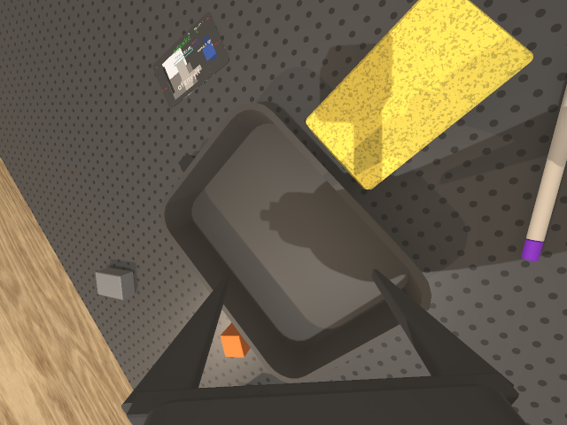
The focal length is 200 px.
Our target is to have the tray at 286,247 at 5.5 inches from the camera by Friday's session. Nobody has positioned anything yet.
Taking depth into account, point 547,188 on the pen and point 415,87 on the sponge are 4.3 inches apart.
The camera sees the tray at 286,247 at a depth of 7.7 inches.
